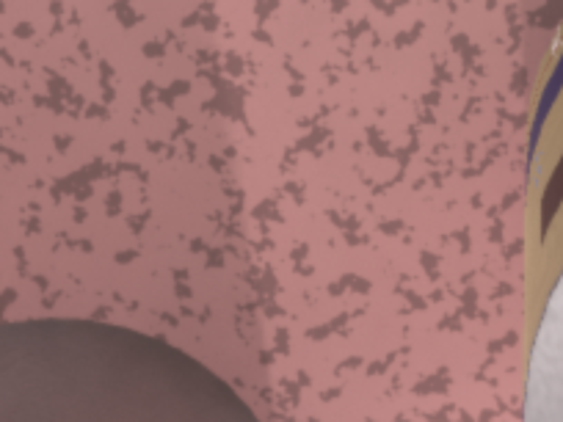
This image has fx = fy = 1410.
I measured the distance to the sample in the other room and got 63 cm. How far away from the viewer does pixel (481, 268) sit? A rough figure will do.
about 25 cm
